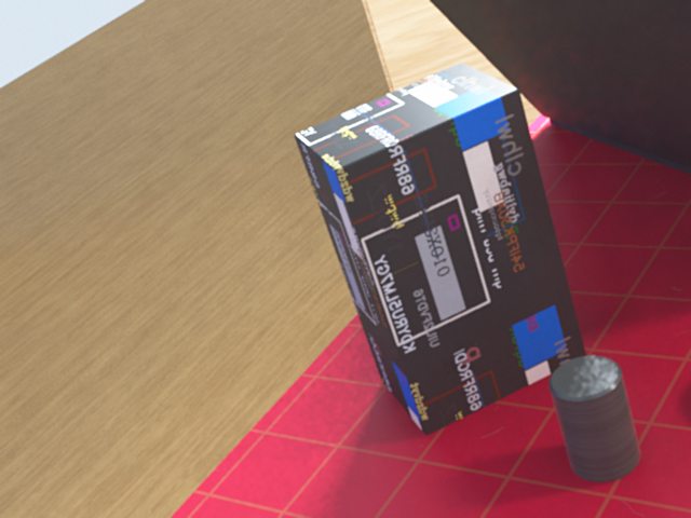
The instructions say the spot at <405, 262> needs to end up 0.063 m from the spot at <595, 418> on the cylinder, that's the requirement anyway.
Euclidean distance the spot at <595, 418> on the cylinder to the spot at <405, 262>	0.122 m
